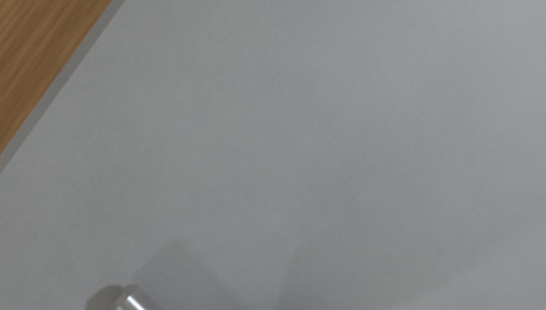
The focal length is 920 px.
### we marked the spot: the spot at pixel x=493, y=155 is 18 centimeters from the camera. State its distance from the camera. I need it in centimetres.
The range from the camera to the spot at pixel x=493, y=155 is 18 centimeters.

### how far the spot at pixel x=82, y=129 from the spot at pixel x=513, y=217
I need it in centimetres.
Taking depth into account, the spot at pixel x=82, y=129 and the spot at pixel x=513, y=217 are 8 centimeters apart.

